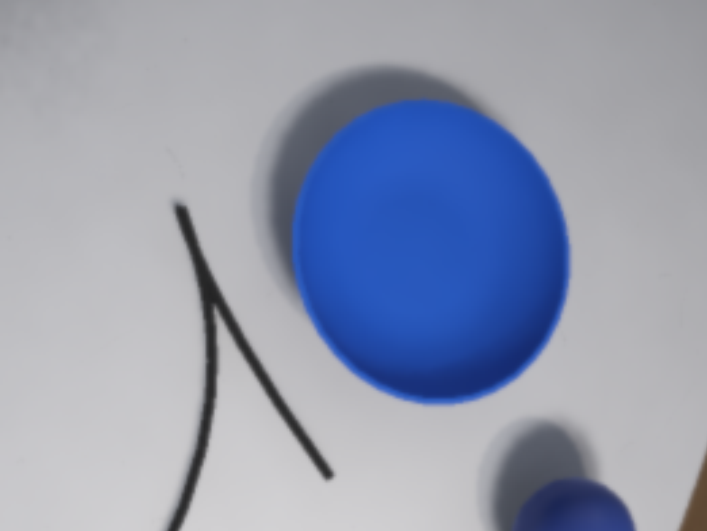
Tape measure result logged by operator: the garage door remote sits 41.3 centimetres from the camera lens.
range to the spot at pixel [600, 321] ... 46.6 centimetres
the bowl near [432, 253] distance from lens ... 43.4 centimetres
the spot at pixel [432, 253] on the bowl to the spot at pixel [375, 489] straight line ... 12.1 centimetres
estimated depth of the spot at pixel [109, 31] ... 39.9 centimetres
